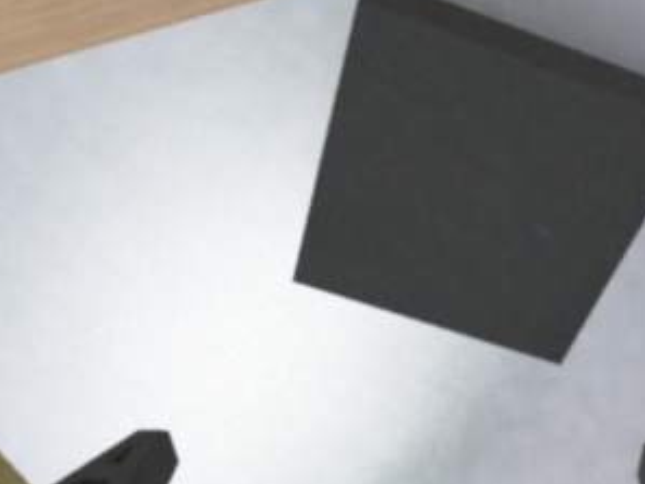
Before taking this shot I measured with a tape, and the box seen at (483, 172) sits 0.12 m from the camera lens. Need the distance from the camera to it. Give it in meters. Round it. 0.12
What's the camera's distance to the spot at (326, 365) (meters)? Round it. 0.18
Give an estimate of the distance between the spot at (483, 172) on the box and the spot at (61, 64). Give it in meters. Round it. 0.09
